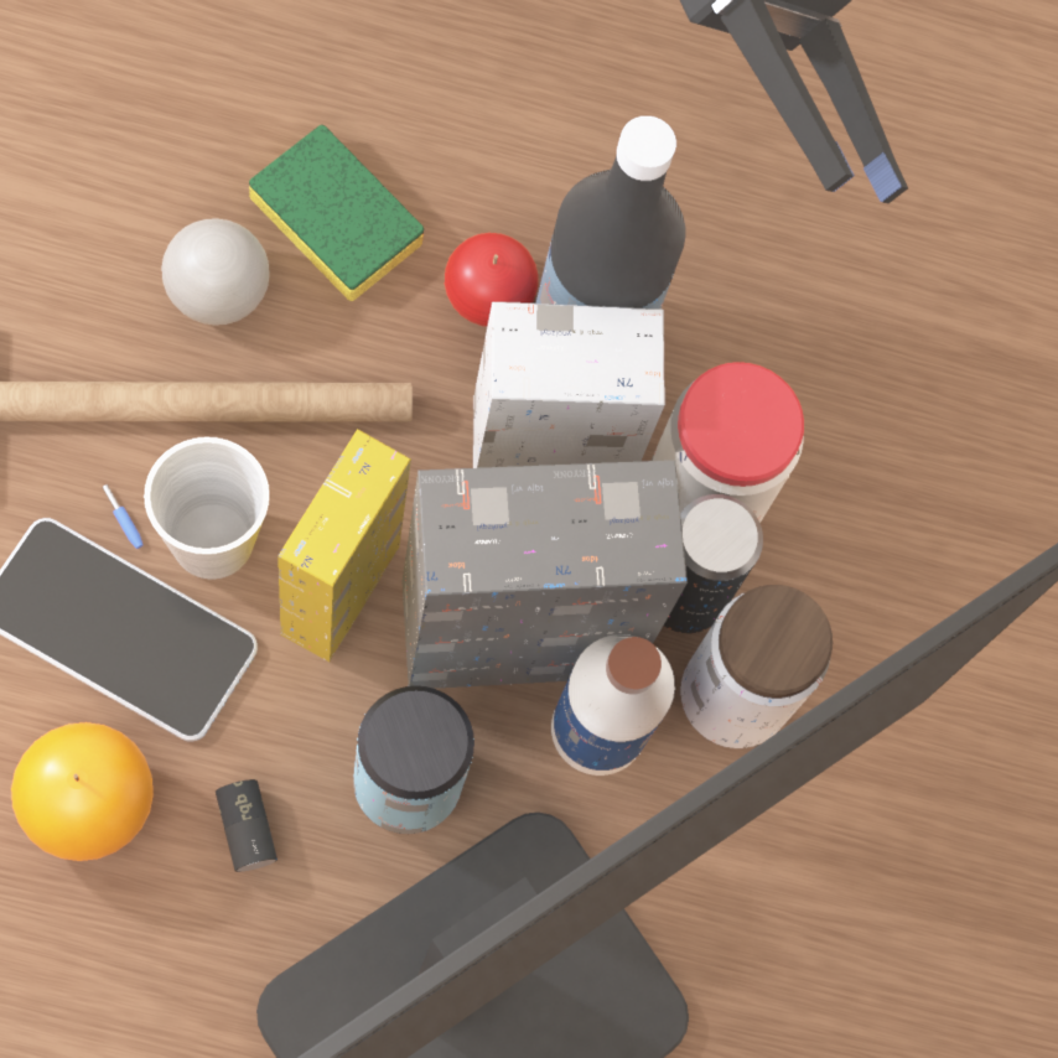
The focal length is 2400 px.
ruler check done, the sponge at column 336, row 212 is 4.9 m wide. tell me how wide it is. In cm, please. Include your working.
4.9 m can't be right, so I'll go by the picture.
Distance ≈ 154.6 cm
Edge pixels: (299, 247), (373, 176)
Size in the image = √((373 − 299)² + (247 − 176)²) = 103 px
Actual size = distance × size in the image ÷ focal length = 154.6 × 103 ÷ 2400 = 6.6 cm
